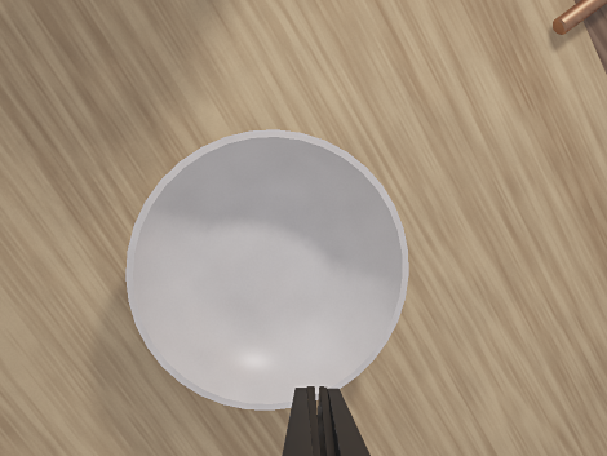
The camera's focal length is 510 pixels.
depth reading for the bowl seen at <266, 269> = 10 inches
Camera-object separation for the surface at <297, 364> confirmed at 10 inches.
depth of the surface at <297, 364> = 10 inches
